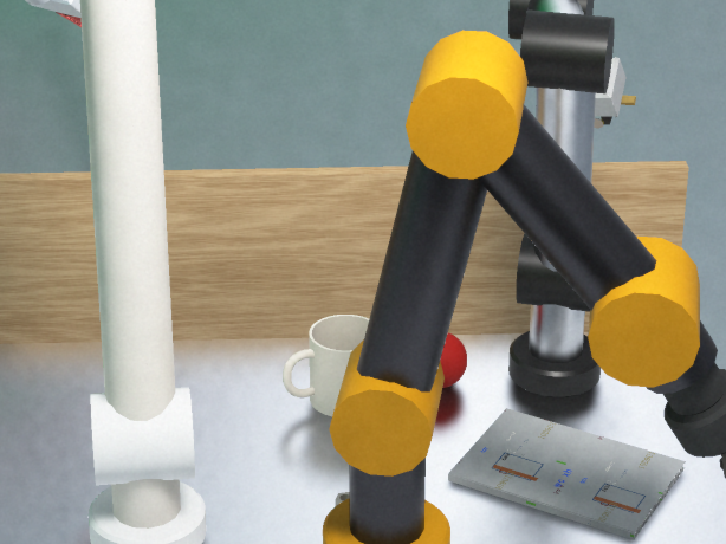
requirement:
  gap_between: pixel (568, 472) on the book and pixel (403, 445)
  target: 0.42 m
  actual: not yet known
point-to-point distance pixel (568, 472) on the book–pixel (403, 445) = 0.31 m
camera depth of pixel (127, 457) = 1.98 m
